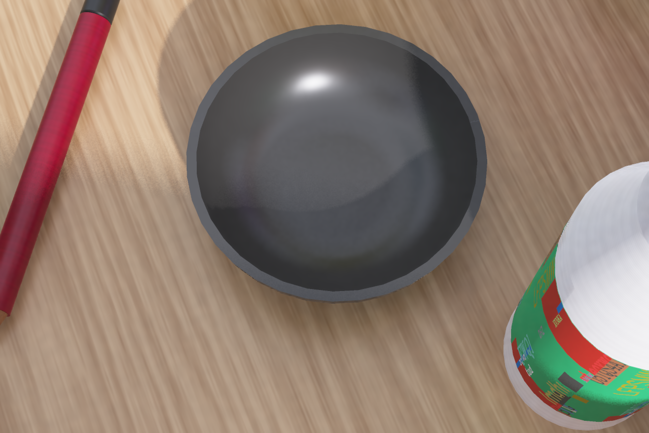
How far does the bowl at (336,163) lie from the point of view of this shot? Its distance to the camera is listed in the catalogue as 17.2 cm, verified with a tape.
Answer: 17.2 cm
